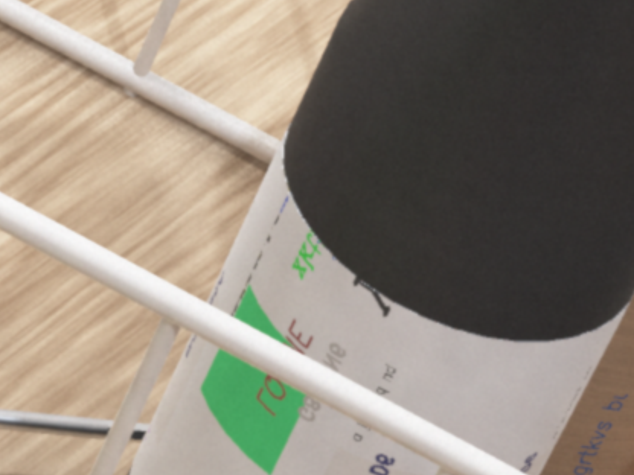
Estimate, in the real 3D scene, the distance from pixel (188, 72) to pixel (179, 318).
259 mm
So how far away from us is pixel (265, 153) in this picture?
1073 mm
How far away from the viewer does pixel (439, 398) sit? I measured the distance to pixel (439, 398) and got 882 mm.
882 mm
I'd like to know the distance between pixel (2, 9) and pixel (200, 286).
72 mm
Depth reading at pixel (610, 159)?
859 mm
